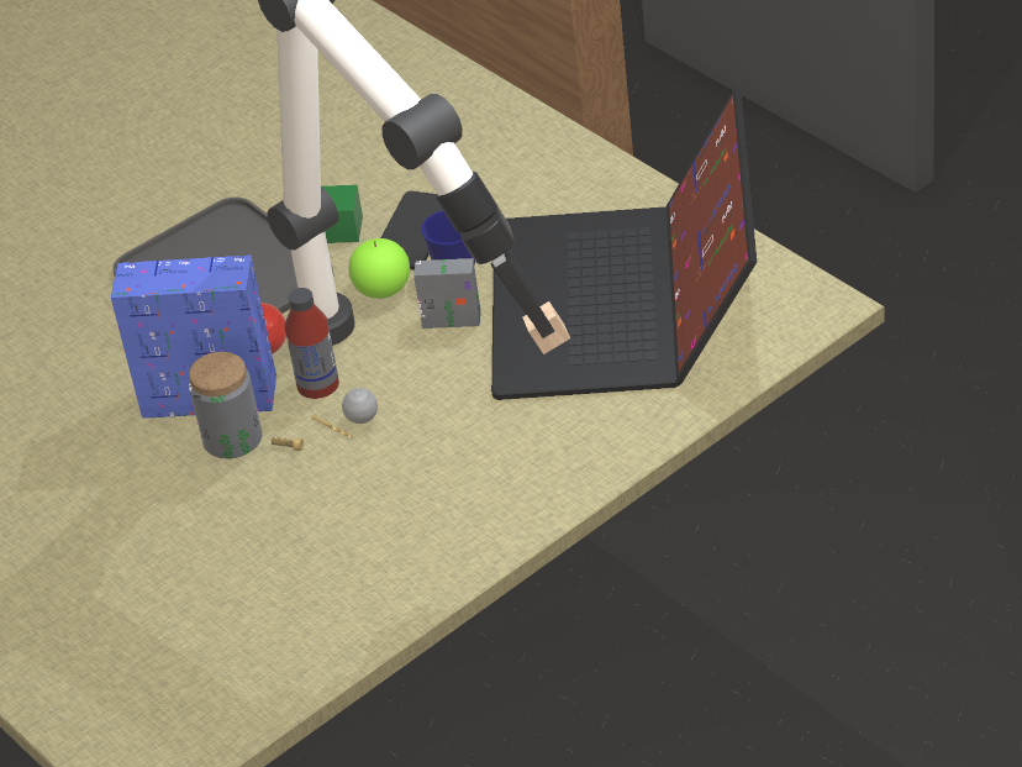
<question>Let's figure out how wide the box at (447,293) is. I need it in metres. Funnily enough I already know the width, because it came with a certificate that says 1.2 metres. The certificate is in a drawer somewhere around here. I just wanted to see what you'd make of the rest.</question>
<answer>Roughly 0.08 metres. The 1.2 metres figure must have the wrong number or unit.</answer>
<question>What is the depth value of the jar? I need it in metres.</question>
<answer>3.35 metres</answer>
